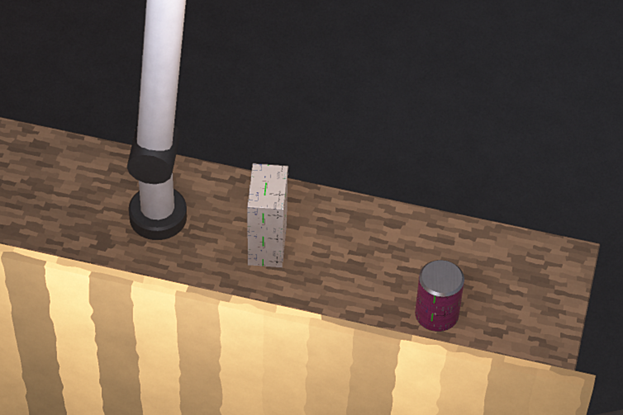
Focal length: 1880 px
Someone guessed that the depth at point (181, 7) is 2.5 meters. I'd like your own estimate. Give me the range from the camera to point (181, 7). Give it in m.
2.82 meters.

